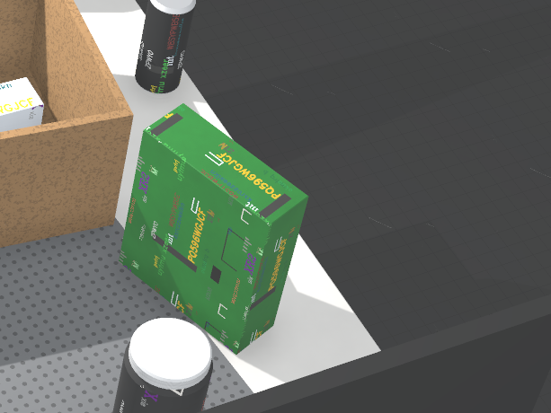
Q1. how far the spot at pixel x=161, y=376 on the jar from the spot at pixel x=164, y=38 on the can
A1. 0.54 m

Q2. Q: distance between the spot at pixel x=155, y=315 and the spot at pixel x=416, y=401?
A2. 0.41 m

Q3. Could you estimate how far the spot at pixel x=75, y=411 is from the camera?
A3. 2.25 m

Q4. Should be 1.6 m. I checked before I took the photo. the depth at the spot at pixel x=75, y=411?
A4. 1.6 m

